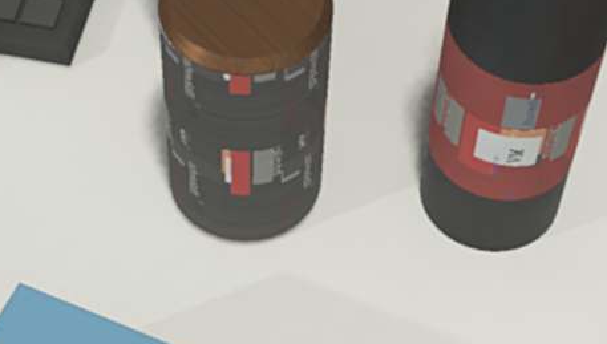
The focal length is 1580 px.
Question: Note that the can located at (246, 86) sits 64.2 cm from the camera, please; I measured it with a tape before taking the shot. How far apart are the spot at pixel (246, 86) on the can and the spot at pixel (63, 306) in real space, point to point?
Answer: 11.6 cm

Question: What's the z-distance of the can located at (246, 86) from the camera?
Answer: 64.2 cm

